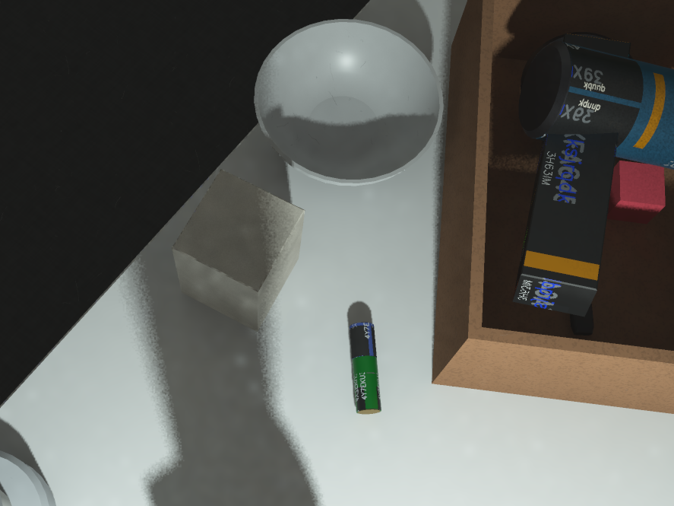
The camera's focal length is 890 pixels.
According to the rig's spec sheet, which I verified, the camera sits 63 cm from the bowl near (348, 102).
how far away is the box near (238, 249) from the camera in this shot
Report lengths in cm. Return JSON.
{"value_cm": 50.2}
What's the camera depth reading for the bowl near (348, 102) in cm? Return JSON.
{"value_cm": 63}
